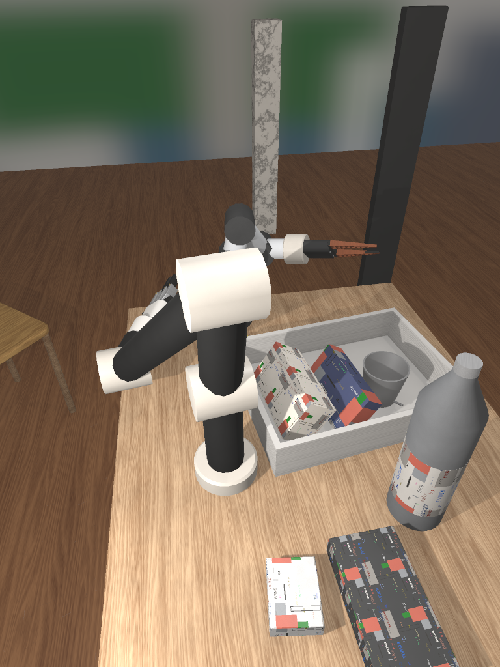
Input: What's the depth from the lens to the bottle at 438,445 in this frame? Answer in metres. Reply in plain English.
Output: Its depth is about 0.577 m.
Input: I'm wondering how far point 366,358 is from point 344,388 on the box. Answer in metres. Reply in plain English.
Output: Somewhere around 0.097 m.
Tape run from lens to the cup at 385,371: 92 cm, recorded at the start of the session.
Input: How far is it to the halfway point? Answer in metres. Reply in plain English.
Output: That would be 0.46 m.
